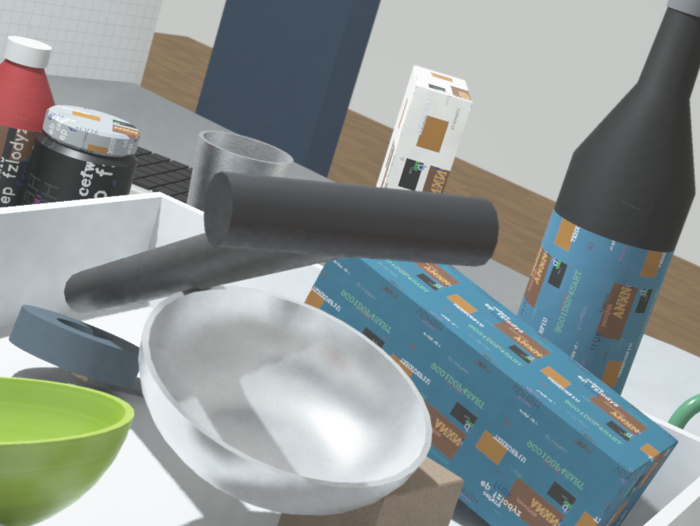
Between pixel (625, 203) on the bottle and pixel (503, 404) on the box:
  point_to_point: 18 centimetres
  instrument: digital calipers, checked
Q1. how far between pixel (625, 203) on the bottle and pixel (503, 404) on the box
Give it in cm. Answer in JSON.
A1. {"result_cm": 18}

